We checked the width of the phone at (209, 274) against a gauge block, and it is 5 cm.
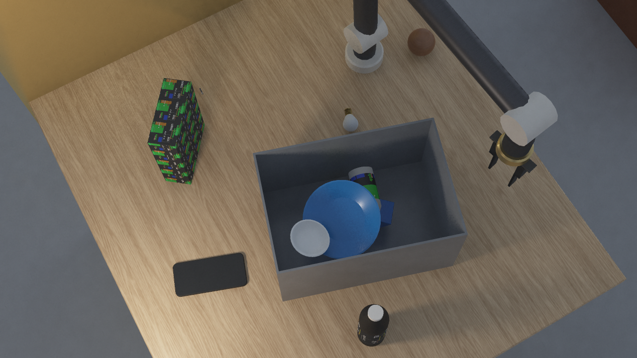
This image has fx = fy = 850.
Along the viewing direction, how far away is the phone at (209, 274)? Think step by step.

Actual size ≈ 5.0 cm (as stated)
Opposite edges: (206, 258), (212, 291)
Size in the image = √((212 − 206)² + (291 − 258)²) = 34 px
Depth = focal length × actual size / size in the image = 850 × 5.0 / 34 = 125.0 cm
